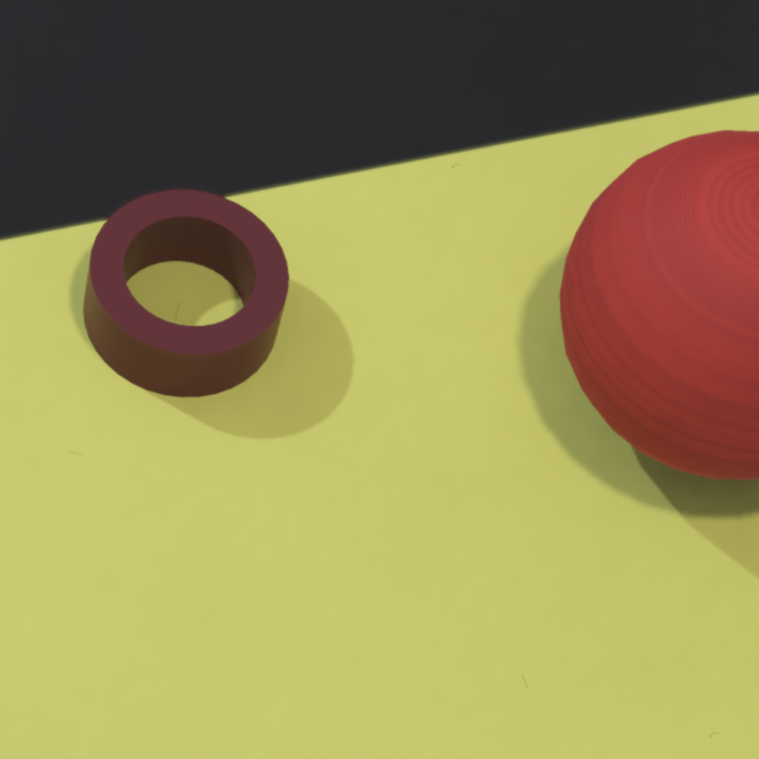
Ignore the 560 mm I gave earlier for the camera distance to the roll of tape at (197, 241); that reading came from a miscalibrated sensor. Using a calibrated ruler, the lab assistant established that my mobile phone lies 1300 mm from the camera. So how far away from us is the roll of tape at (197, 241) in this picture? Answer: Approx. 671 mm
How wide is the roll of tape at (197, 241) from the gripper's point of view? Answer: Approx. 47 mm
